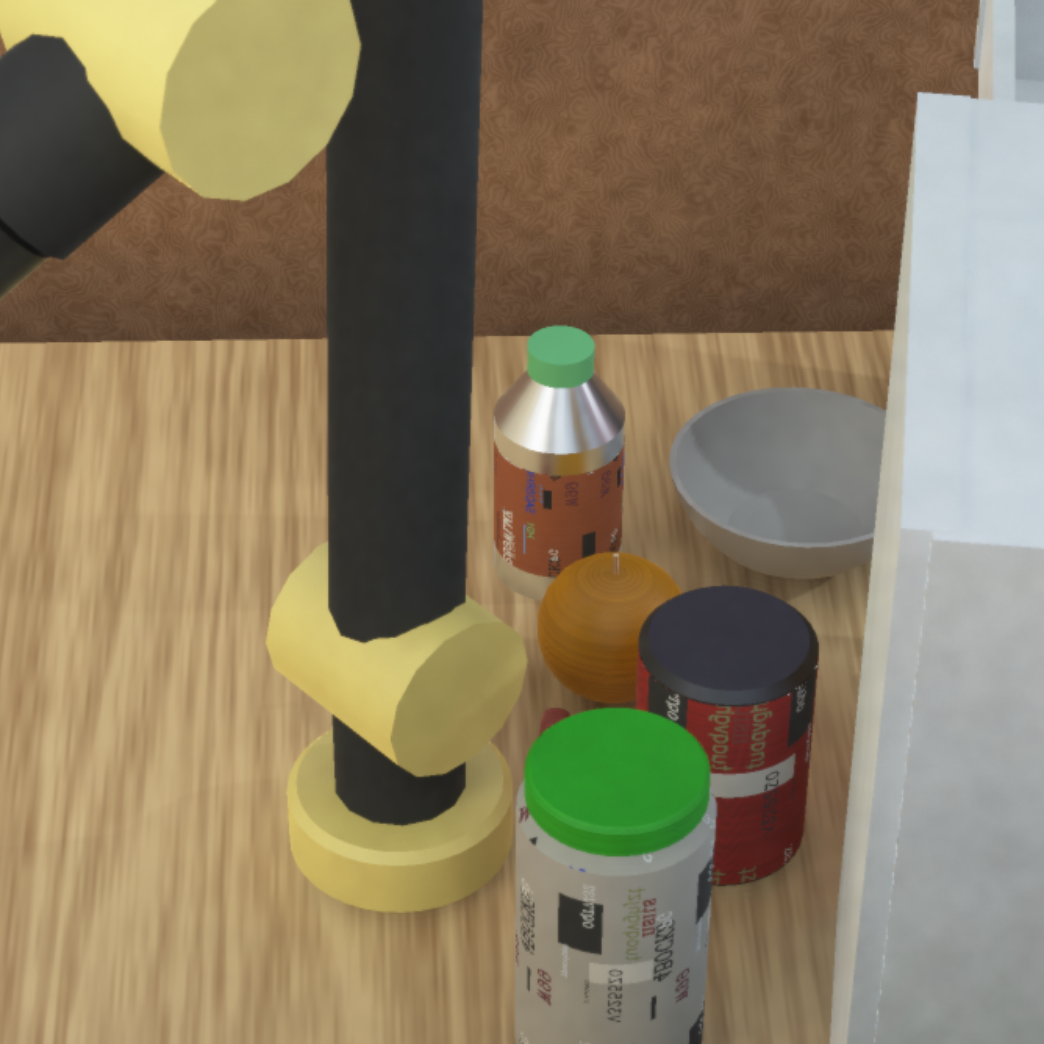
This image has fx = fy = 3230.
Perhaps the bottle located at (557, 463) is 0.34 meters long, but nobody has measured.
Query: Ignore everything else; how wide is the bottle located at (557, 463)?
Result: 0.06 meters
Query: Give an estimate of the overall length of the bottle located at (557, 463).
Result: 0.12 meters
